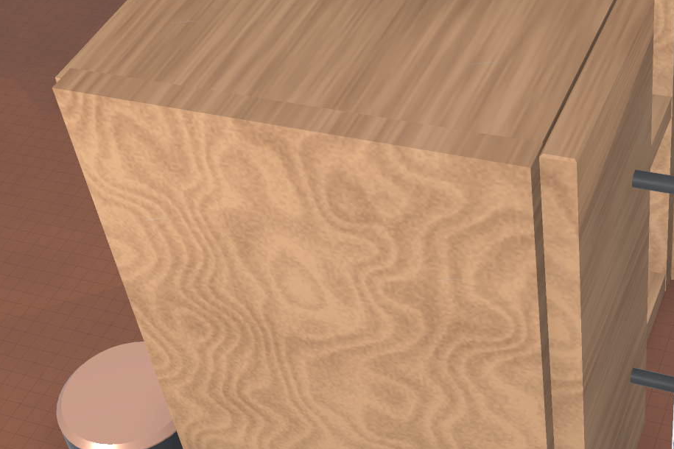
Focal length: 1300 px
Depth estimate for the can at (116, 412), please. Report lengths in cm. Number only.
74.1
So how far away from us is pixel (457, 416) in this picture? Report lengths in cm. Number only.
58.4
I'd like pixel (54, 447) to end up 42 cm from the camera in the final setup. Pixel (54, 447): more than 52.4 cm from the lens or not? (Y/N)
Y
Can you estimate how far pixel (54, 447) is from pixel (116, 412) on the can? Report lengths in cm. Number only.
6
